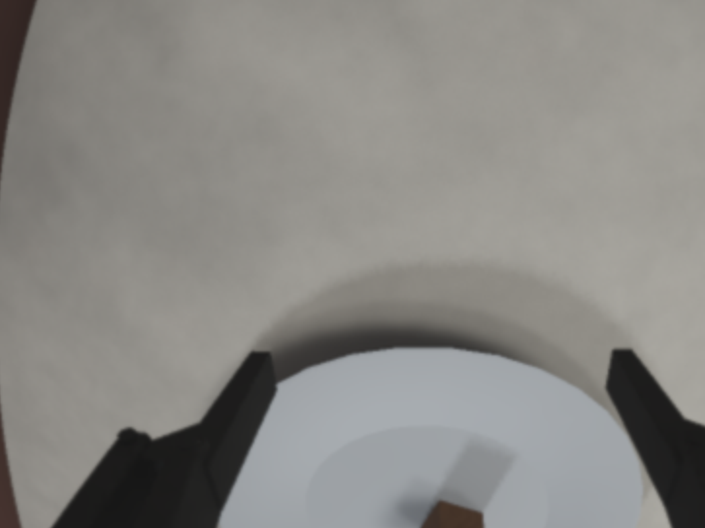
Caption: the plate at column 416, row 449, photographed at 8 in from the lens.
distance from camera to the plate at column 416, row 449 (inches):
8
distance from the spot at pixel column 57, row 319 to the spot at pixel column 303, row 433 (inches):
5.1
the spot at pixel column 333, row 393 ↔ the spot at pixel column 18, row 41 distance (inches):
14.7
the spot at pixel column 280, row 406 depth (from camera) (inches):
7.6
